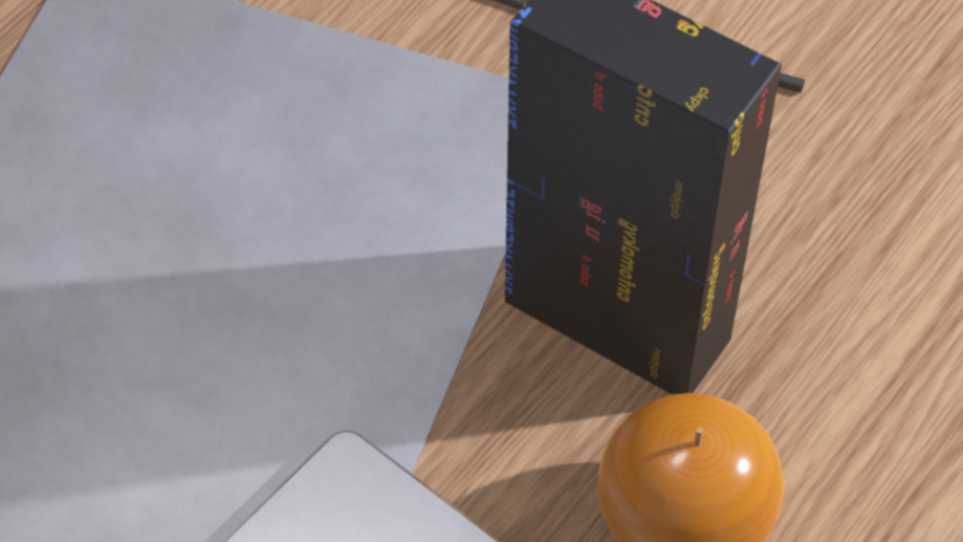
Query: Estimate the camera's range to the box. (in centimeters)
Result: 79.1
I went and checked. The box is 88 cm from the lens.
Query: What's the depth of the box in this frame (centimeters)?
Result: 88
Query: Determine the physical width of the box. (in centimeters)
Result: 10.6
